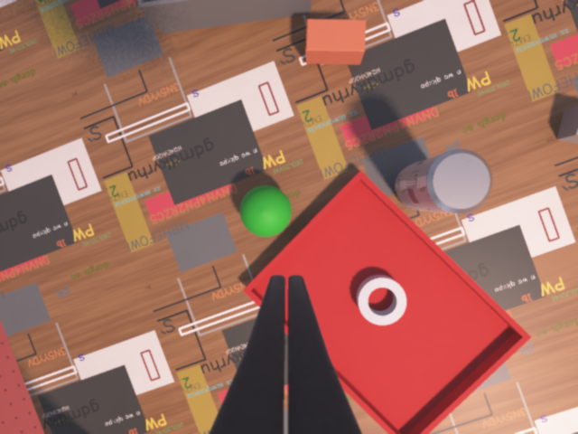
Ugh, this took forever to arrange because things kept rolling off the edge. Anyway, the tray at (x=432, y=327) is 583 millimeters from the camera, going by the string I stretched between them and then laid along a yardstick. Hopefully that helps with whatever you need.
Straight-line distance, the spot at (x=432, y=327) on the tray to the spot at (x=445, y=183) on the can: 266 millimeters.
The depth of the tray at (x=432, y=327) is 583 millimeters.
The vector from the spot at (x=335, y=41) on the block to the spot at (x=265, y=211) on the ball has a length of 242 millimeters.
